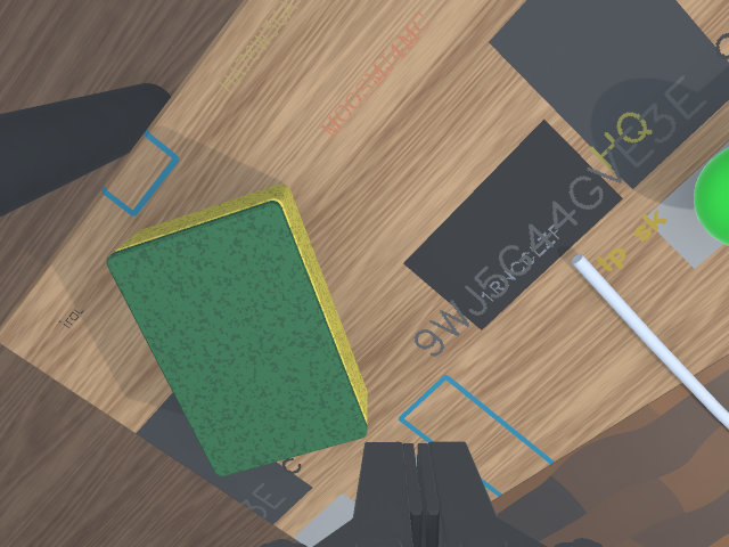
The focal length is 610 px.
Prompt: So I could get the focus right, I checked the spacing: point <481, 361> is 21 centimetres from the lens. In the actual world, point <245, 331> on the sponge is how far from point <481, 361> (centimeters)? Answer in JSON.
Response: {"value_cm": 8.3}

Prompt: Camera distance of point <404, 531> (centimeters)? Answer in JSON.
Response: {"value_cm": 7.1}

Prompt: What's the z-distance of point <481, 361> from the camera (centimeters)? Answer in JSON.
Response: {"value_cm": 21}

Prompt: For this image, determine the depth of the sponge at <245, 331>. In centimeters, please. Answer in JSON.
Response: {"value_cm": 17.7}

